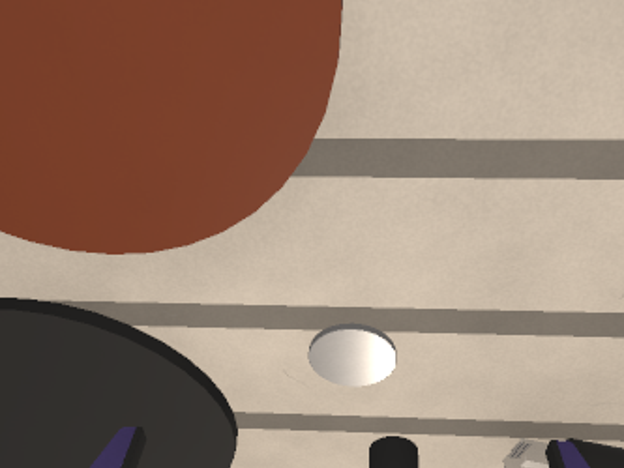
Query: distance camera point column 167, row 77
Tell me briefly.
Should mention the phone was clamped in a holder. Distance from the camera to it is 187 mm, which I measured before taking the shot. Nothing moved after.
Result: 187 mm.
